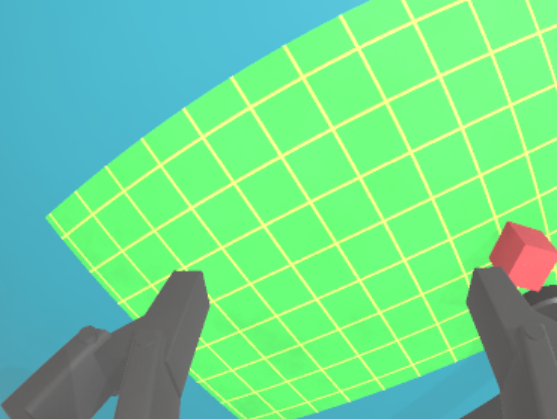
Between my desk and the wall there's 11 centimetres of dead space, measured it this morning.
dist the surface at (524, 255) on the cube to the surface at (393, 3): 18.4 centimetres
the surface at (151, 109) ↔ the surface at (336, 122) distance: 12.1 centimetres
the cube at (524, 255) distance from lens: 24 centimetres
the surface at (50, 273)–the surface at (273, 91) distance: 25.5 centimetres
